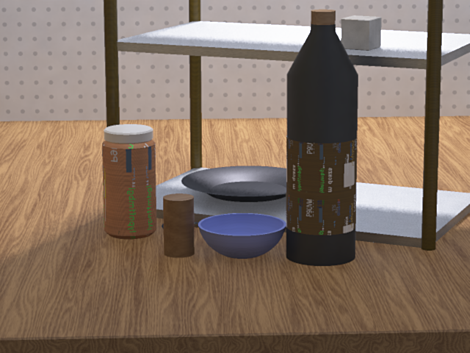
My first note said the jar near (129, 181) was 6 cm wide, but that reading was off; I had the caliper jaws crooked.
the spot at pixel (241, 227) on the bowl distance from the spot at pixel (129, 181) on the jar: 16 cm
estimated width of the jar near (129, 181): 7 cm
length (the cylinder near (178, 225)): 8 cm
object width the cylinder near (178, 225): 4 cm
